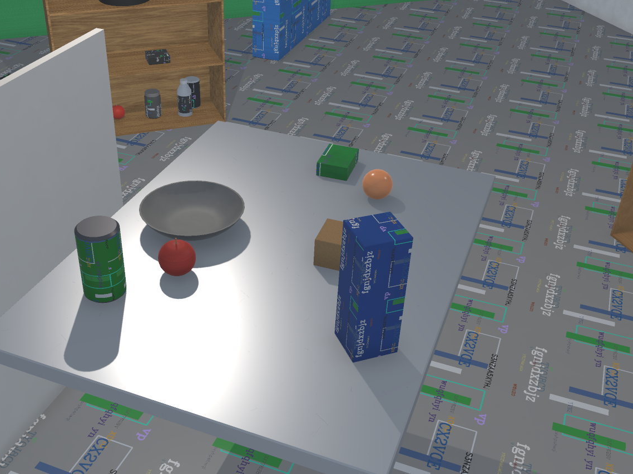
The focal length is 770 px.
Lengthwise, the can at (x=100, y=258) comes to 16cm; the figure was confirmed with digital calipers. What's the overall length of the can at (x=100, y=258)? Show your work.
Physical span ≈ 16.0 cm (as stated)
No estimate is needed, so the answer is 16.0 cm.
